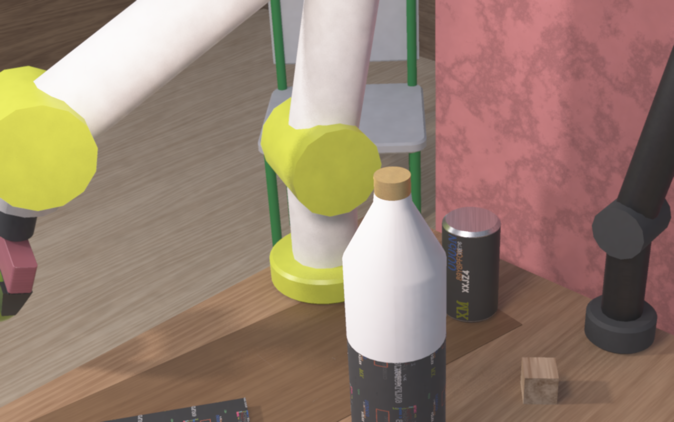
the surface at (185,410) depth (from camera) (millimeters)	990
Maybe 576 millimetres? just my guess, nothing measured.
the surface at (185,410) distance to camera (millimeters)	990
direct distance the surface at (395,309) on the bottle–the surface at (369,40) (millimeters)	388
